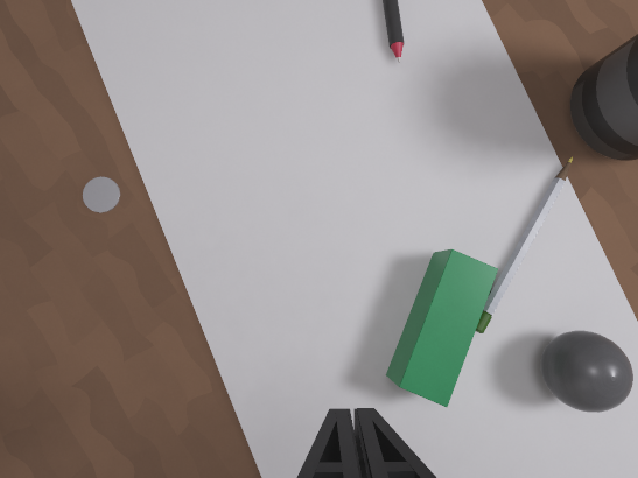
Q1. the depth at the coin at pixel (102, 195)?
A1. about 26.2 cm

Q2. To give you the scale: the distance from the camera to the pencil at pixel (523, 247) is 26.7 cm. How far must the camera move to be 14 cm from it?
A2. 12.7 cm

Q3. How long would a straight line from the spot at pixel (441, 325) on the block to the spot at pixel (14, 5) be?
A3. about 31 cm

